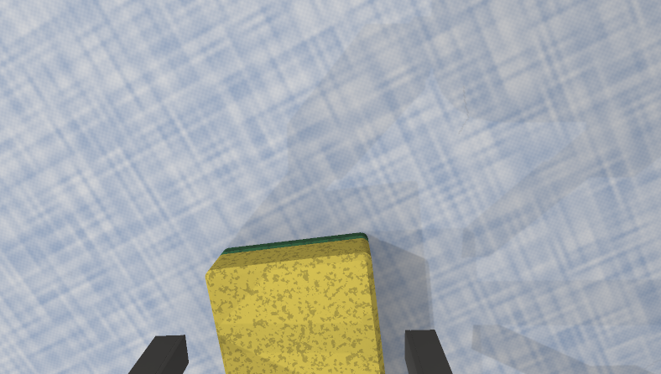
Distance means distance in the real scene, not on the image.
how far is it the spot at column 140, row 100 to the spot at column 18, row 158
about 0.056 m
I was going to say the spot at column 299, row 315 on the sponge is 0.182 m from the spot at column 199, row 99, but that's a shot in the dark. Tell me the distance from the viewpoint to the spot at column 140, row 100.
about 0.159 m
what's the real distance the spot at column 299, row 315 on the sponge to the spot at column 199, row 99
about 0.089 m
